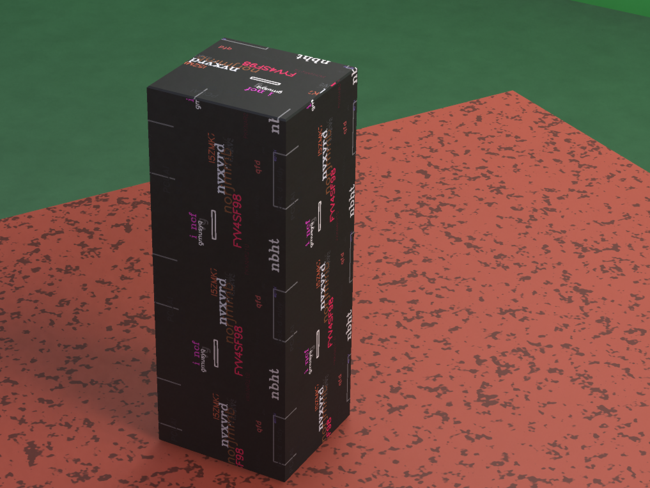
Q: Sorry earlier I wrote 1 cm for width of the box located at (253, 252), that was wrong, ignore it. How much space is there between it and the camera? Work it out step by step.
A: Actual size ≈ 10.0 cm
Opposite edges: (153, 257), (352, 261)
Size in the image = √((352 − 153)² + (261 − 257)²) = 199 px
Focal length ≈ 1880 px
Depth = focal length × actual size ÷ size in the image = 1880 × 10.0 ÷ 199 = 94.5 cm
